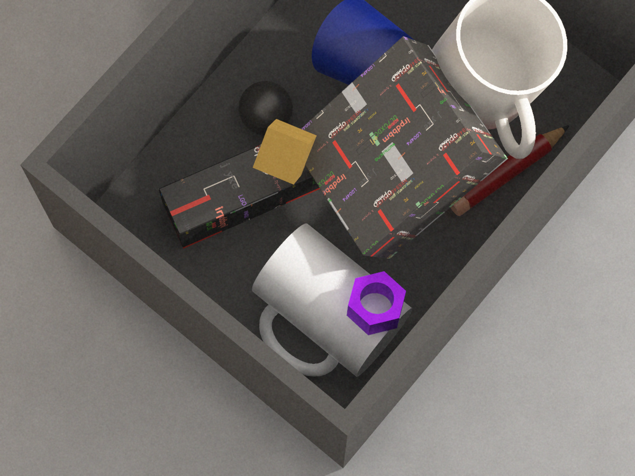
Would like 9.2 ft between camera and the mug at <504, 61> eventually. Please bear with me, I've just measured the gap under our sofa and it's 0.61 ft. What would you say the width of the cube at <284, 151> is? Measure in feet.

roughly 0.1 ft

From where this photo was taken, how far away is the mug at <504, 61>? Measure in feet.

Maybe 4.6 ft.

